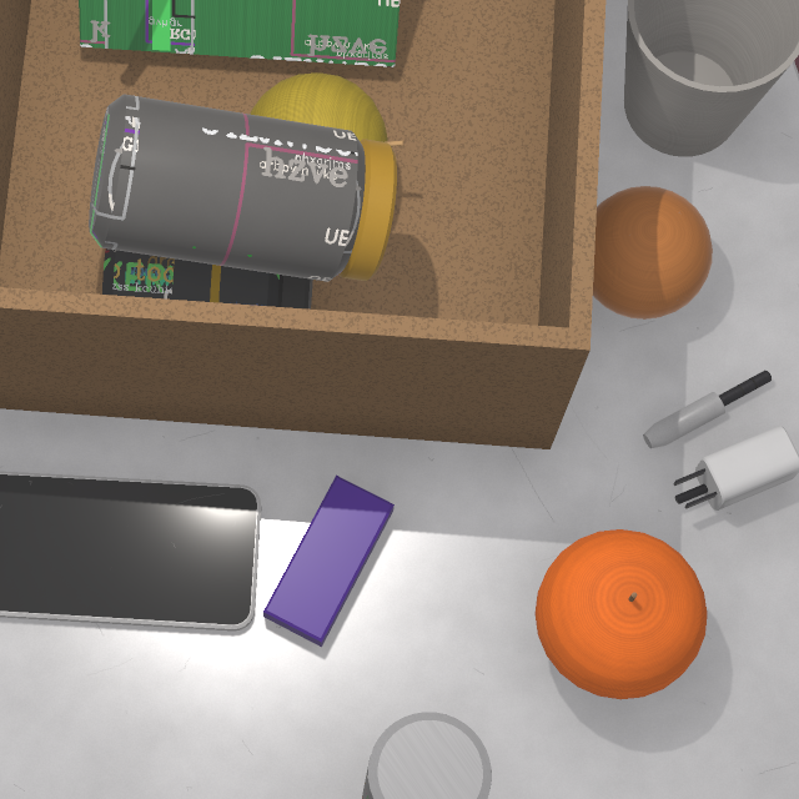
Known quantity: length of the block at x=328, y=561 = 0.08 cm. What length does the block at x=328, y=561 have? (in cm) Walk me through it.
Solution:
0.08 cm can't be right, so I'll go by the picture.
Distance ≈ 109.9 cm
Edge pixels: (291, 631), (365, 490)
Size in pixels = √((365 - 291)² + (631 - 490)²) = 159 px
Focal length ≈ 2230 px
Actual size = distance × size in pixels / focal length = 109.9 × 159 / 2230 = 7.8 cm
